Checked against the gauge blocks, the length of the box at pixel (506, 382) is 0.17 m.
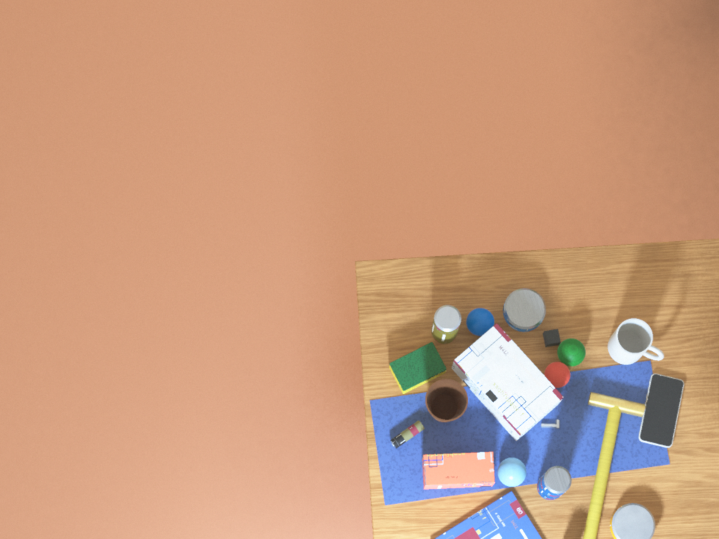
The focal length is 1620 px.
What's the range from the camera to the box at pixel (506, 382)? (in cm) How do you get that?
Actual size ≈ 17.0 cm (given)
Opposite edges: (473, 344), (540, 419)
Apparent size = √((540 − 473)² + (419 − 344)²) = 101 px
Depth = focal length × actual size ÷ apparent size = 1620 × 17.0 ÷ 101 = 272.7 cm
